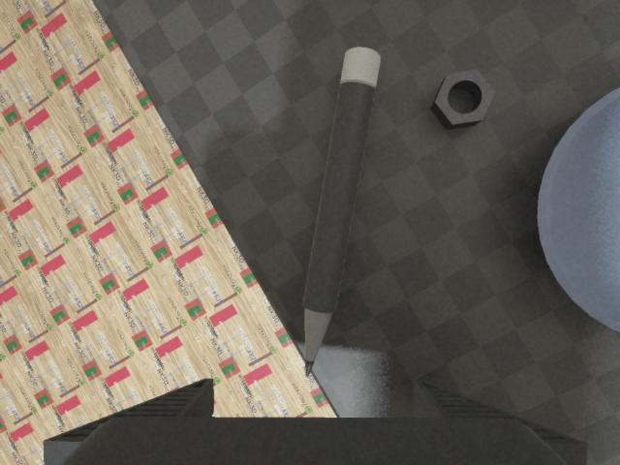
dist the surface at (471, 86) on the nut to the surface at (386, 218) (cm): 6.1
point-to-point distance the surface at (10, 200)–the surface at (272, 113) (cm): 111.8
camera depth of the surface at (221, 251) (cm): 90.2
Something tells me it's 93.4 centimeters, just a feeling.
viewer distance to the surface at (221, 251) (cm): 90.2
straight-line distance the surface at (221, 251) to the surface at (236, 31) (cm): 77.6
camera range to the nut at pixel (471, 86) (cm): 14.5
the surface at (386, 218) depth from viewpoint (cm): 15.8
